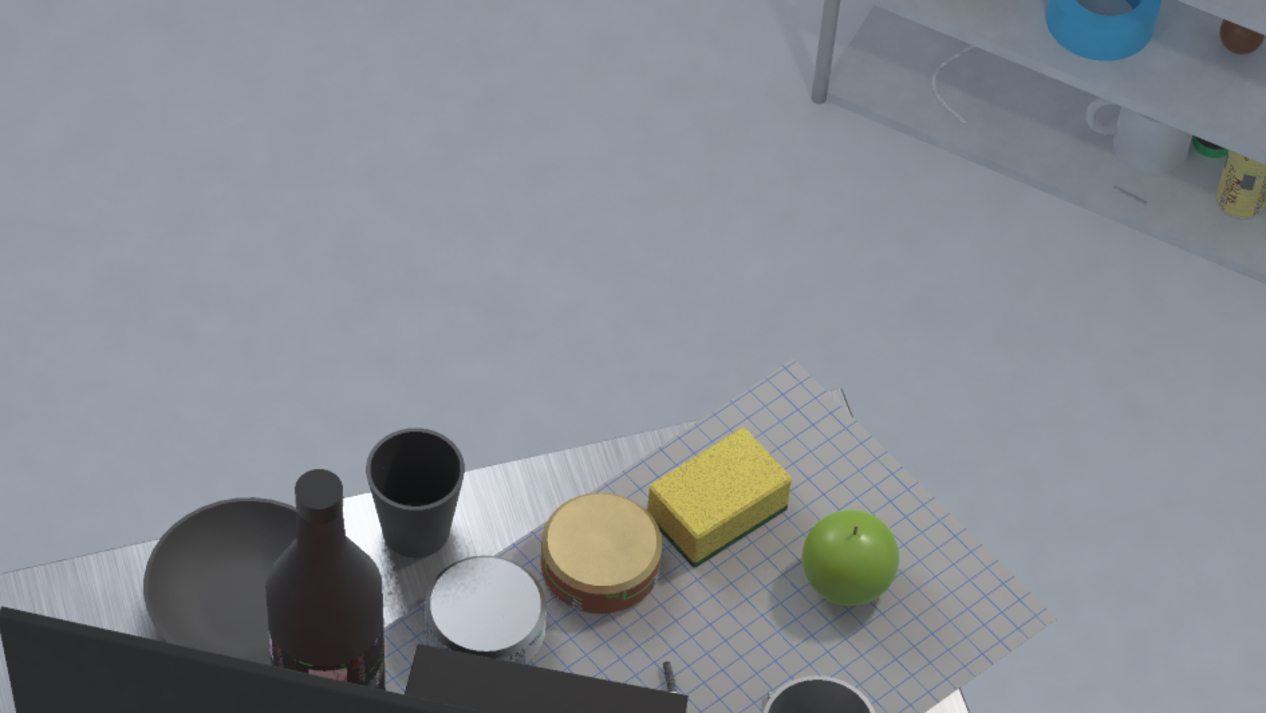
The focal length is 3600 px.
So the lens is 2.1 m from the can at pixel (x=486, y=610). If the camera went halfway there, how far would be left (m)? 1.05 m
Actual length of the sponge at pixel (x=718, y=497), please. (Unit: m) 0.08 m
